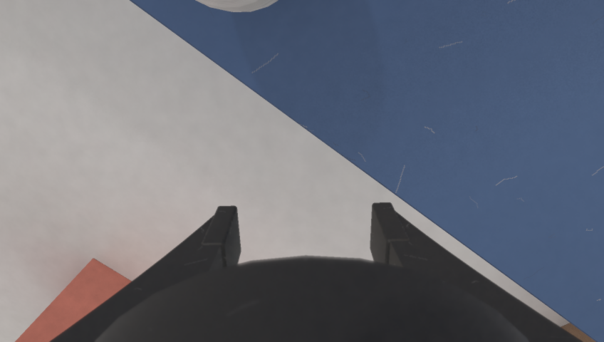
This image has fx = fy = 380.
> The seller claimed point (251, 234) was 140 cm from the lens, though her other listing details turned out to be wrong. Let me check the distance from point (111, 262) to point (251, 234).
79 cm
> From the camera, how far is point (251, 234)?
152 cm
